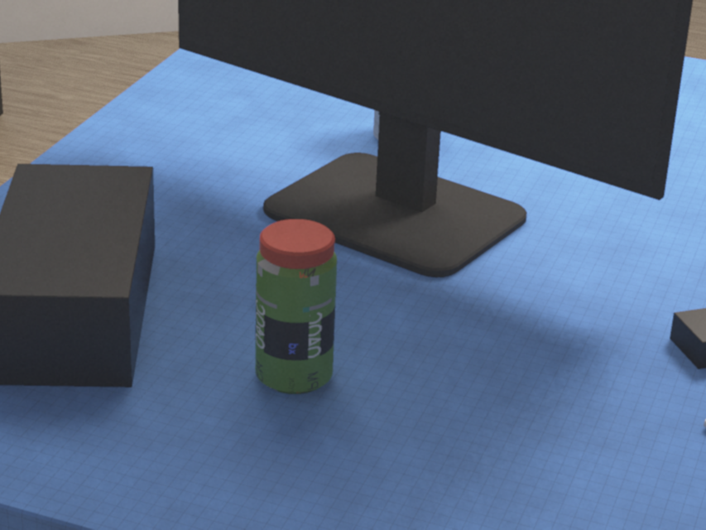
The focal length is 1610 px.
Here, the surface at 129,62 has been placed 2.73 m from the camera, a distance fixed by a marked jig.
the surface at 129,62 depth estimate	2.73 m.
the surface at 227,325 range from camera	0.99 m.
